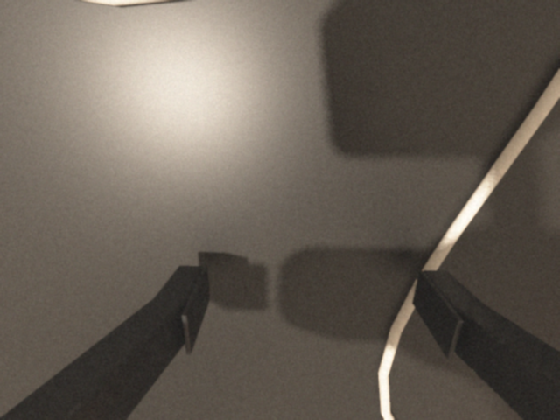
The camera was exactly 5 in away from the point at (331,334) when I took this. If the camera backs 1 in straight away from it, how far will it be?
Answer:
6 in
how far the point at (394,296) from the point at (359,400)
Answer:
About 2.4 in
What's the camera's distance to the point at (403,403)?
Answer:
About 5.6 in
